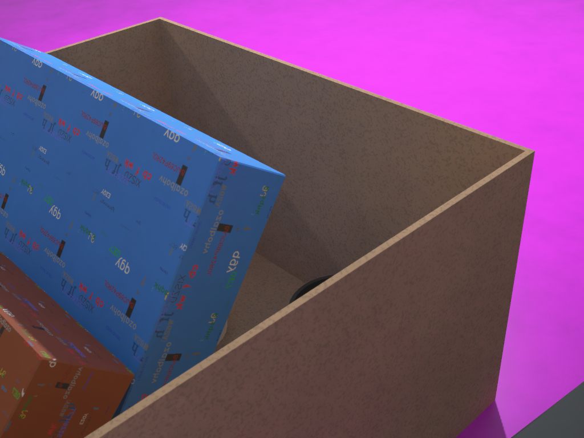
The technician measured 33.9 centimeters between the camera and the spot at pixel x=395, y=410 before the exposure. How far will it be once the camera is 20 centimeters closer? 13.9 centimeters
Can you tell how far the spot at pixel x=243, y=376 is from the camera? 24.5 centimeters
